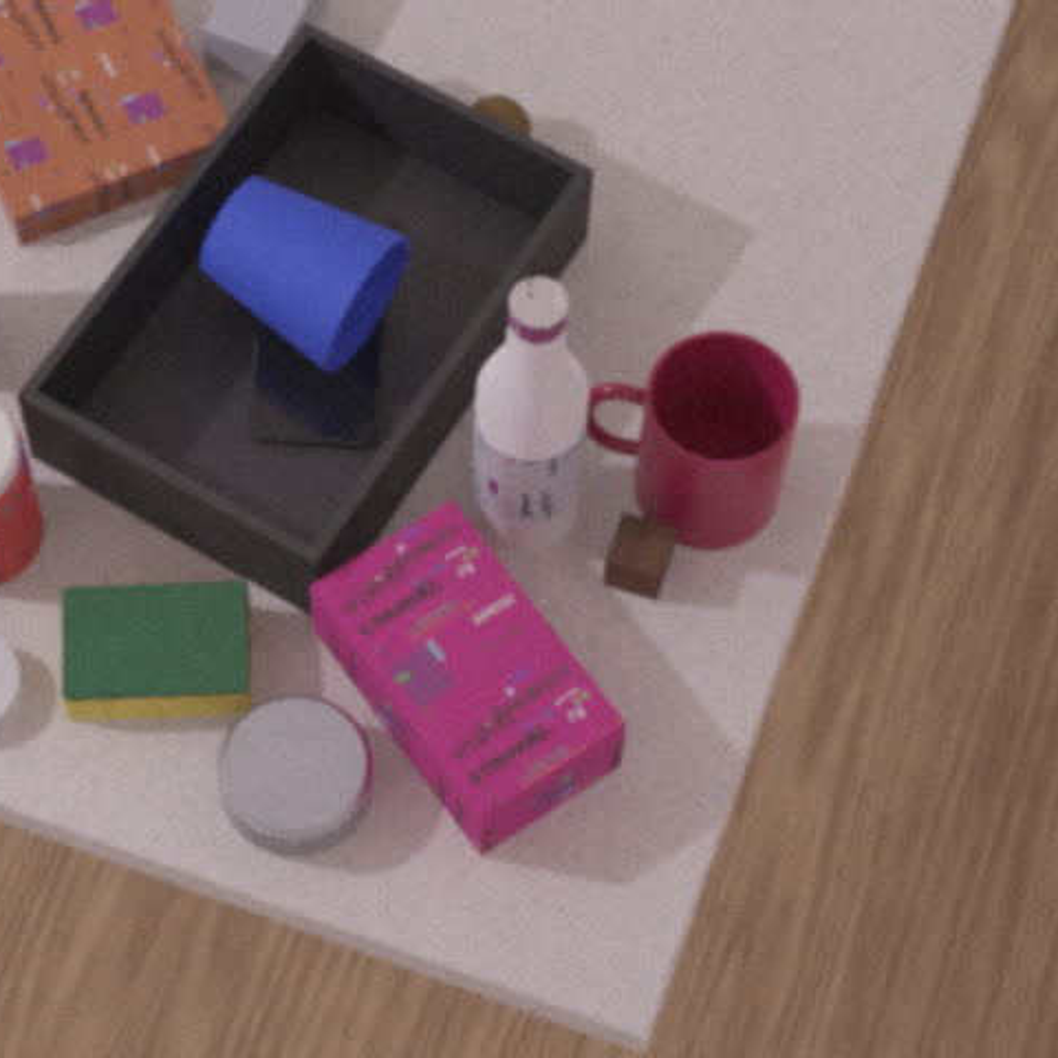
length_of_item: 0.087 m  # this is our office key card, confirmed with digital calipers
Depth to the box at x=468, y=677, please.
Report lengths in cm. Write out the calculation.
Actual size ≈ 17.5 cm
Opposite edges: (374, 547), (564, 804)
Apparent size = √((564 - 374)² + (804 - 547)²) = 320 px
Focal length ≈ 3030 px
Depth = focal length × actual size / apparent size = 3030 × 17.5 / 320 = 165.7 cm
